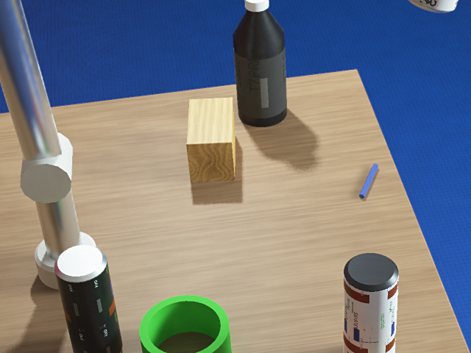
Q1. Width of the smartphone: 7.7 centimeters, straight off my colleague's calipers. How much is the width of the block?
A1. 6.1 centimeters

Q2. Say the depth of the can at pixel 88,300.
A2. 108.9 centimeters

